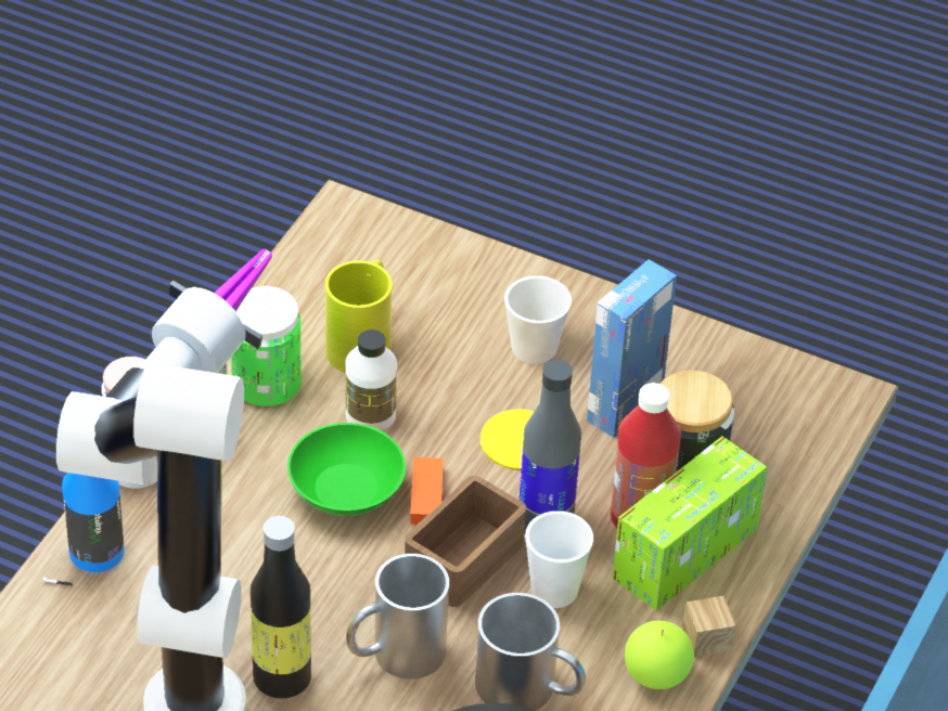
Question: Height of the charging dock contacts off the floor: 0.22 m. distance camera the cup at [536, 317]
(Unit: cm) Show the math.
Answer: Actual size: about 6.3 cm
Opposite edges: (508, 320), (565, 320)
Apparent size = 565 - 508 = 57 px
Focal length: about 2980 px
Depth = focal length * actual size / apparent size = 2980 * 6.3 / 57 = 329.4 cm
